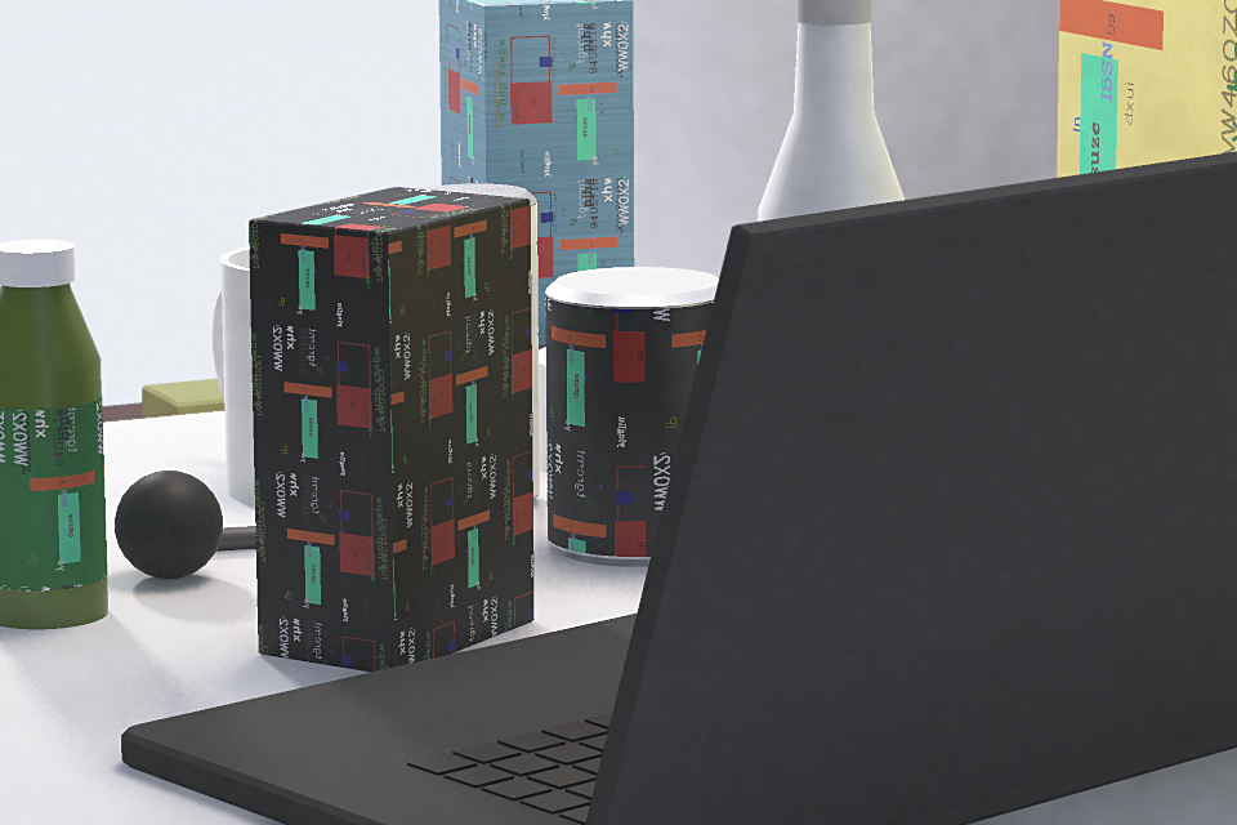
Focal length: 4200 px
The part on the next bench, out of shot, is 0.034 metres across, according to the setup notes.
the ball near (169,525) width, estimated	0.04 metres
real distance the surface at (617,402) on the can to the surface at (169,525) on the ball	0.18 metres
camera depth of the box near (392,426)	1.5 metres
